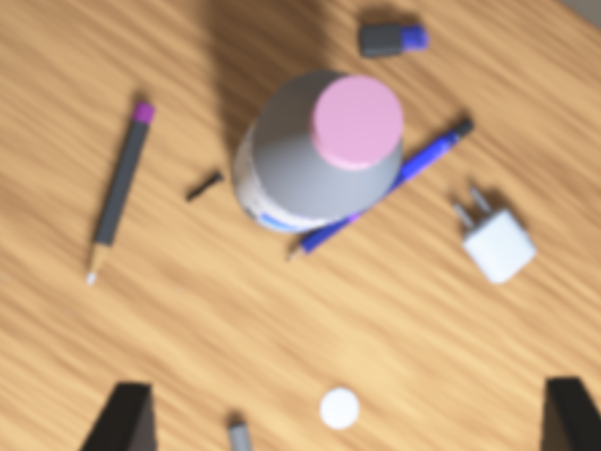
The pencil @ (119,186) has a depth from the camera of 458 millimetres.
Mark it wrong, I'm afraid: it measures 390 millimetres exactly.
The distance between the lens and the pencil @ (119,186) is 390 millimetres.
